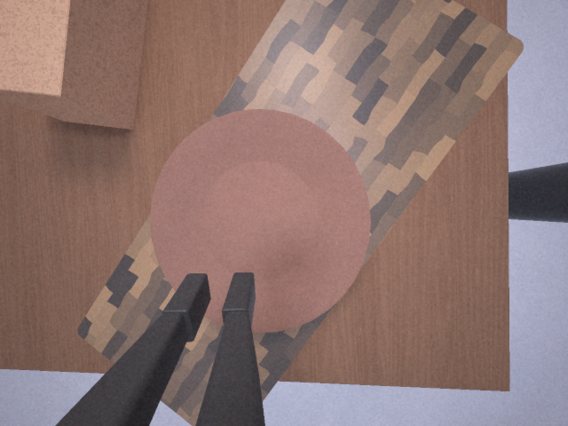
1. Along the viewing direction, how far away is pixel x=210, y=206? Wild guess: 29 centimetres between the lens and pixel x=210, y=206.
About 24.3 centimetres.
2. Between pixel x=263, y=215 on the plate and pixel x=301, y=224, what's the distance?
About 4.4 centimetres.
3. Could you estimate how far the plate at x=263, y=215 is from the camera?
About 23.8 centimetres.
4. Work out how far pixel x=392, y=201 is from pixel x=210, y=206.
About 20.4 centimetres.
